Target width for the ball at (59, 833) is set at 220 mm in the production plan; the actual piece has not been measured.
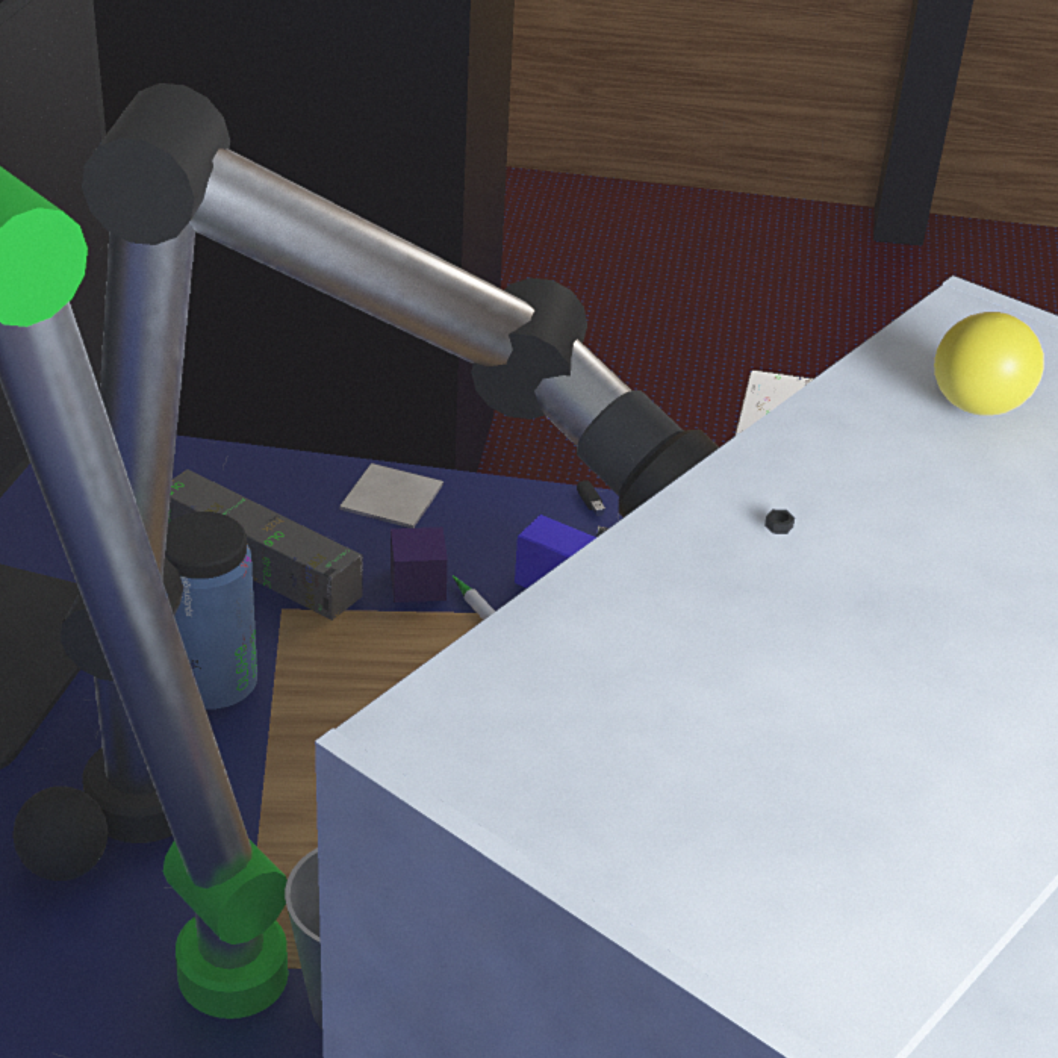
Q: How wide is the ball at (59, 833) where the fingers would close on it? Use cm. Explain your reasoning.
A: Depth ~ 130.6 cm
Edges: (26, 866), (93, 800)
Size in the image = sqrt((93 - 26)**2 + (866 - 800)**2) = 94 px
Focal length ~ 1910 px
Real size = depth * size in the image / focal length = 130.6 * 94 / 1910 = 6.4 cm
